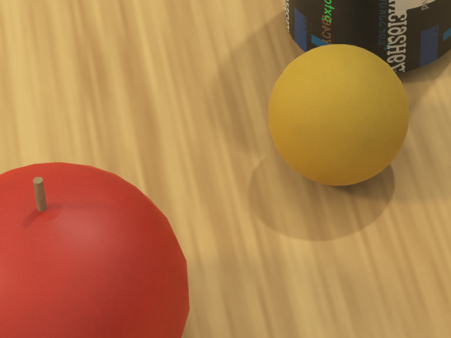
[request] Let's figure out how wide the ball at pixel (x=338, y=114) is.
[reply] 43mm.
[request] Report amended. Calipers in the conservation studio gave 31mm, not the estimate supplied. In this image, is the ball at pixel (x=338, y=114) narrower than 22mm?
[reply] No.
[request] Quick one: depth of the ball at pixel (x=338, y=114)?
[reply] 393mm.
